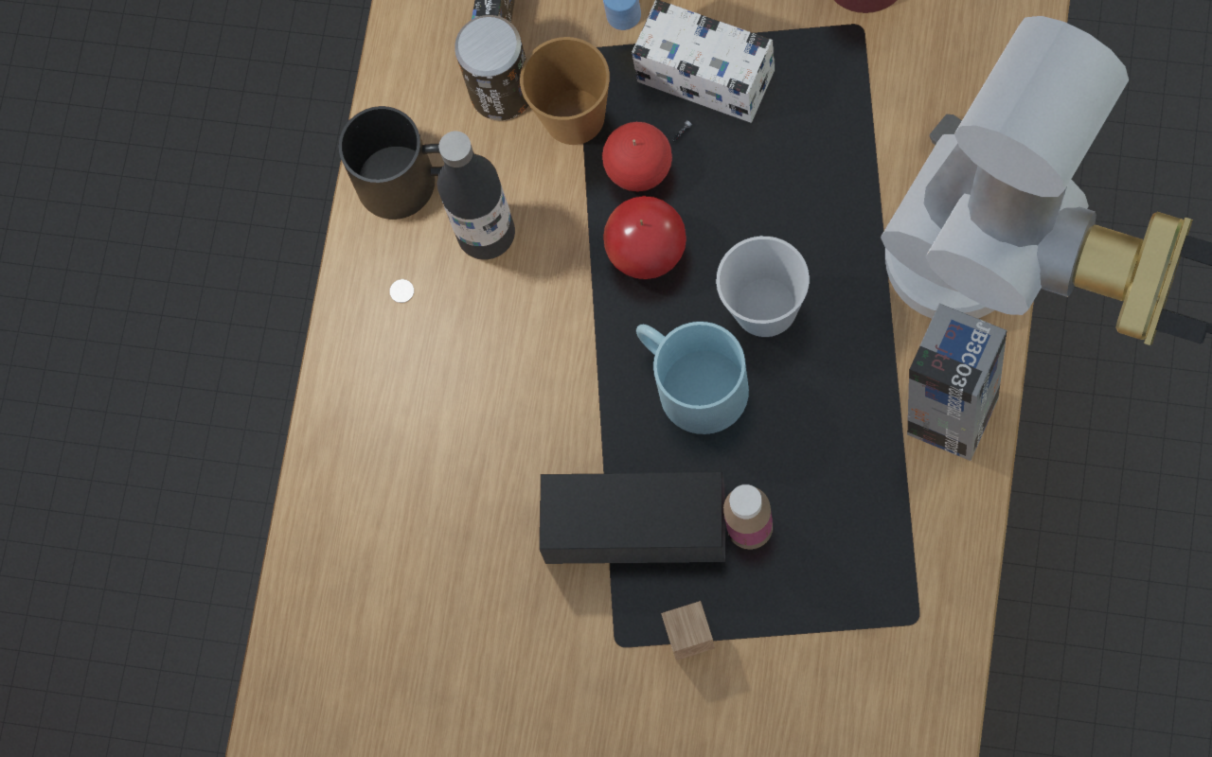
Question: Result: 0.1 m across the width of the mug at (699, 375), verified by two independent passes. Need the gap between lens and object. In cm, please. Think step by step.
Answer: True span ≈ 10.0 cm (from the question)
Endpoints: (657, 386), (744, 355)
Span in the image = sqrt((744 - 657)^2 + (386 - 355)^2) = 92 px
Focal length ≈ 2990 px
Distance = focal length * true span / span in the image = 2990 * 10.0 / 92 = 325.0 cm
